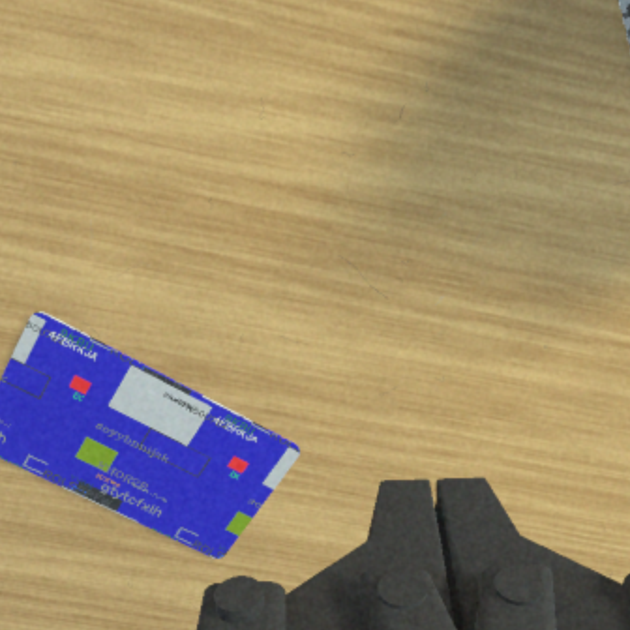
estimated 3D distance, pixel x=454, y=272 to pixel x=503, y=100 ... 45 mm.
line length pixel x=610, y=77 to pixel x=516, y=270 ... 52 mm.
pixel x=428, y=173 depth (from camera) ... 195 mm.
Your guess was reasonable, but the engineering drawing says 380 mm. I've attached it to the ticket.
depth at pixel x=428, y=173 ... 380 mm.
